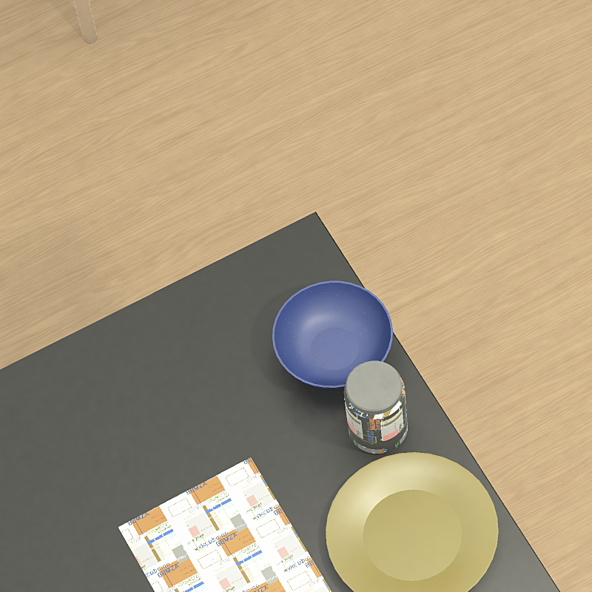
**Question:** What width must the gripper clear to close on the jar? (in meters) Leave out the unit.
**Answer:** 0.08

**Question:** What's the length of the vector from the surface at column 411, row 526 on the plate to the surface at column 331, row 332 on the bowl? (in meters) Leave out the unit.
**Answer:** 0.33

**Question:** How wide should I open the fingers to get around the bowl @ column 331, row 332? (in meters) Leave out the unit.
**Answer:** 0.17

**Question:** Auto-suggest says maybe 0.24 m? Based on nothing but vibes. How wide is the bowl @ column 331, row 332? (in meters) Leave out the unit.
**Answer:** 0.17

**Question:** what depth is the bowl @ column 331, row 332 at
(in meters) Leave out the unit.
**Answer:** 3.8

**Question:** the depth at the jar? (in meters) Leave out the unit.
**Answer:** 3.59

